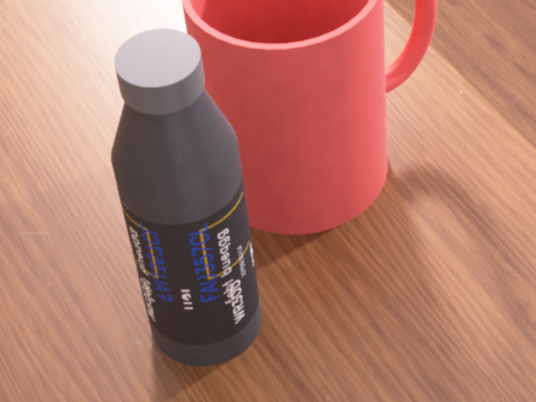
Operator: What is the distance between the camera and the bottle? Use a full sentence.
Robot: The range from the camera to the bottle is 498 millimetres.
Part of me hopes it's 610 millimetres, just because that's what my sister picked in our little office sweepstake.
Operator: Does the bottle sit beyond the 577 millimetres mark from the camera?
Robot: no
